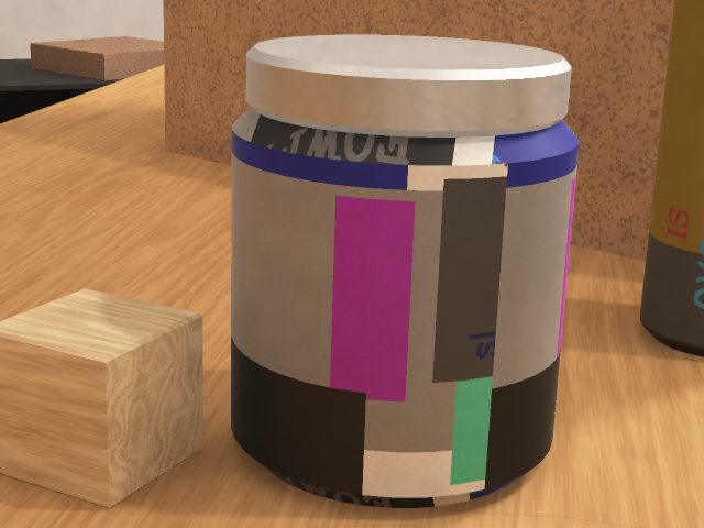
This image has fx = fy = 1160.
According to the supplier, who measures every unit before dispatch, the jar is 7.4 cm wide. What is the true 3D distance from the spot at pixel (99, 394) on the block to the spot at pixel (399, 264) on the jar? ~6.8 cm
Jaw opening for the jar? 7.4 cm
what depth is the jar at ~23 cm
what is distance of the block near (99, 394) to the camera ~23.9 cm
